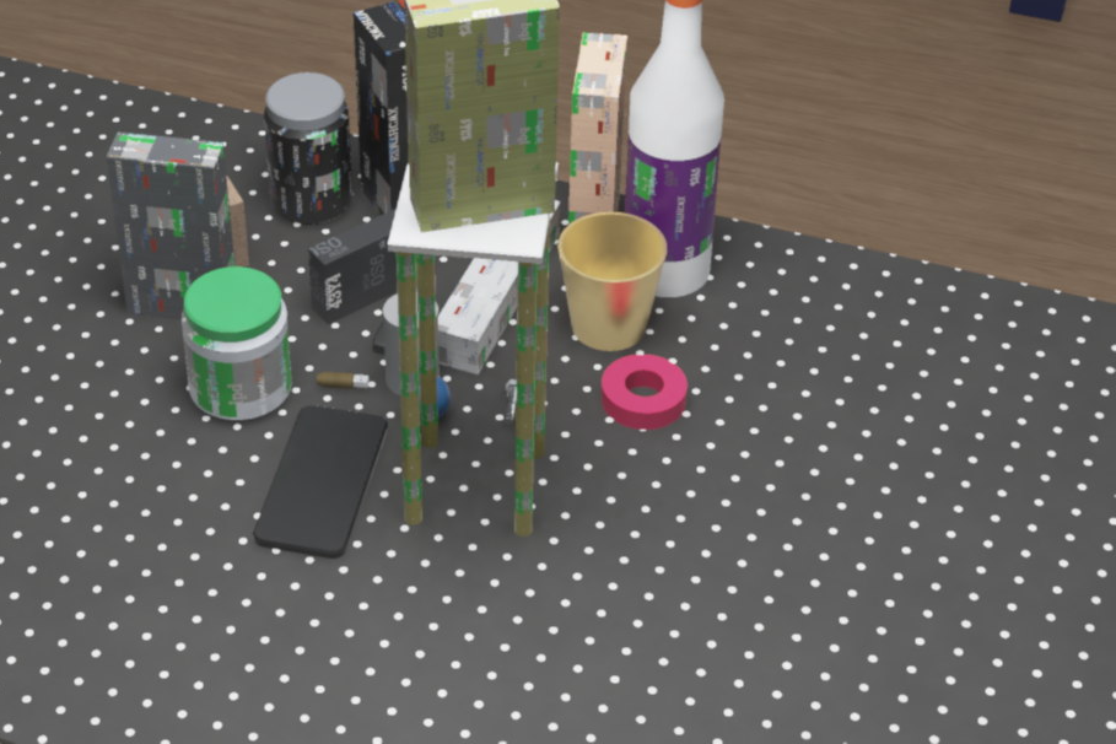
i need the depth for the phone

Approx. 1.84 m

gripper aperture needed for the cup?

Approx. 0.08 m

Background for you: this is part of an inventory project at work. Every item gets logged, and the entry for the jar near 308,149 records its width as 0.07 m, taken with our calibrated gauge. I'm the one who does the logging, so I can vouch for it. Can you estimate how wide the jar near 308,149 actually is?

0.07 m

